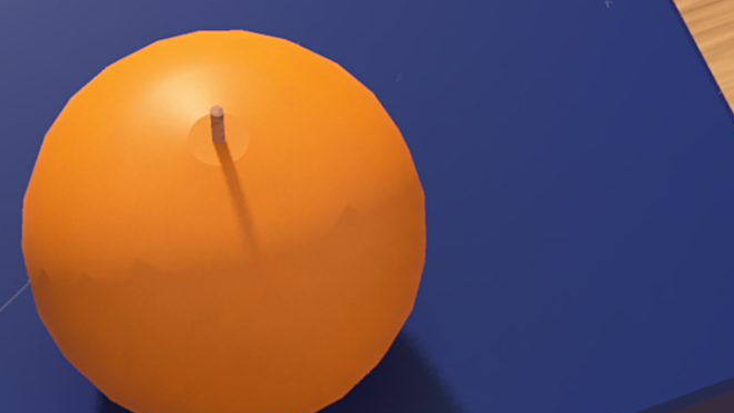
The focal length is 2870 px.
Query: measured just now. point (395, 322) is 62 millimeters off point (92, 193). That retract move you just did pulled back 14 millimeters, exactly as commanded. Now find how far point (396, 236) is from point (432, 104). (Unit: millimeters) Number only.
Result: 79
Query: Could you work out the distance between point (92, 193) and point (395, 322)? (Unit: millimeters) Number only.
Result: 62
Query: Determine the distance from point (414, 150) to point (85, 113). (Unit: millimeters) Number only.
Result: 91
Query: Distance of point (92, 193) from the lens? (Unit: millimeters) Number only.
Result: 512
